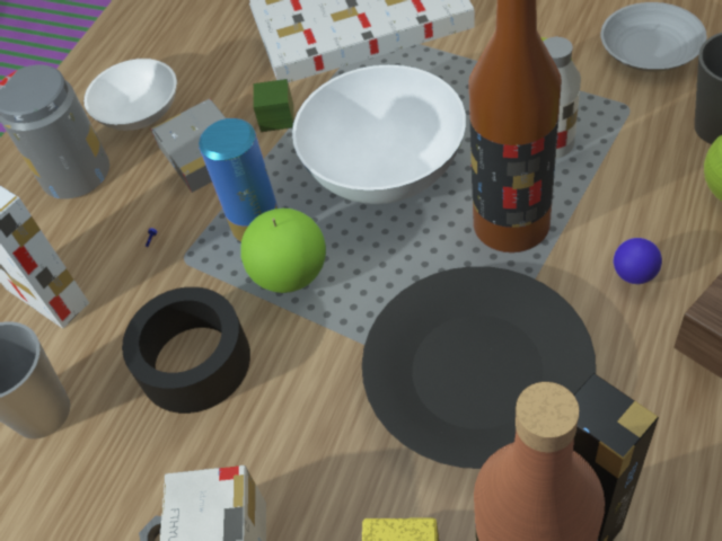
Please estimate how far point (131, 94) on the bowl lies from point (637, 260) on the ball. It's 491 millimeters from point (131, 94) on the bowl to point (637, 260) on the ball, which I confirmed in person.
491 millimeters
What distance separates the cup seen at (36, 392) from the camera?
Roughly 591 millimeters
